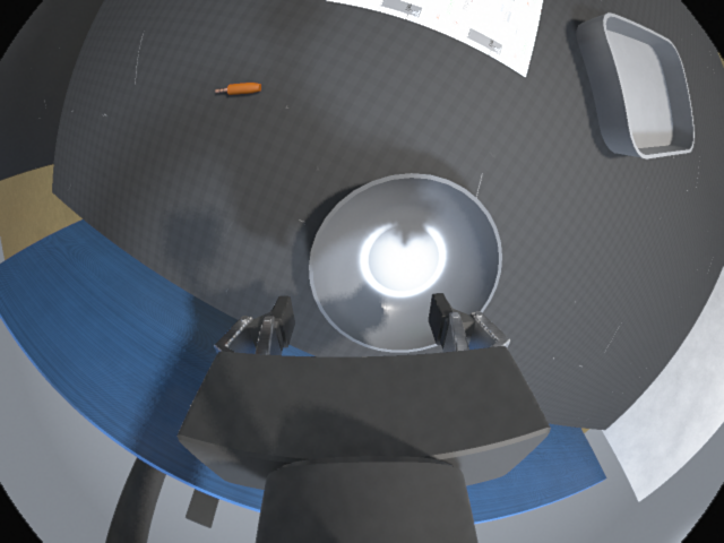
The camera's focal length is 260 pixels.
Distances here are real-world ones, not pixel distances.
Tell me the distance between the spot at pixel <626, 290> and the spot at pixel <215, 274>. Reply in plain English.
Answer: They're about 548 millimeters apart.
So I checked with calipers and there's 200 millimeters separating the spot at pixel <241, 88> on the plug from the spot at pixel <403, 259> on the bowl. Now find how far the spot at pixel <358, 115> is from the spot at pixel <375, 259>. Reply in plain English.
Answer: I get 121 millimeters.
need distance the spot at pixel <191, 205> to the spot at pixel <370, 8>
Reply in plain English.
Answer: It comes to 236 millimeters.
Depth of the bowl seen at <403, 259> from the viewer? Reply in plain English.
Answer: It's 225 millimeters away.
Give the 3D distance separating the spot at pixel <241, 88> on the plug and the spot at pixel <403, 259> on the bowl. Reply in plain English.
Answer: It's 200 millimeters.
